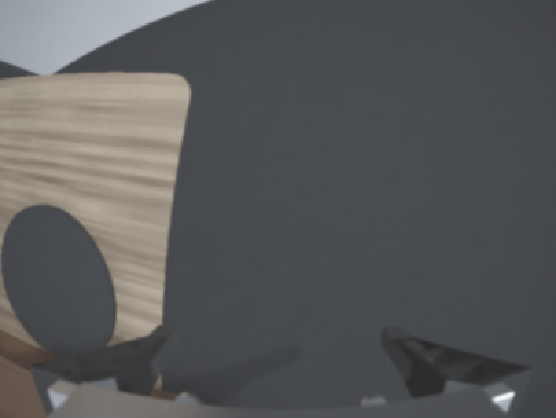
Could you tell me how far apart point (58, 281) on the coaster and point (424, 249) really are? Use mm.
183 mm.
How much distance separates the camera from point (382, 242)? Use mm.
126 mm.
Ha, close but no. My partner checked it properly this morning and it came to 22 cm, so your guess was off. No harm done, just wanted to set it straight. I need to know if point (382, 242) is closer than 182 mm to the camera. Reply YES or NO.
NO.
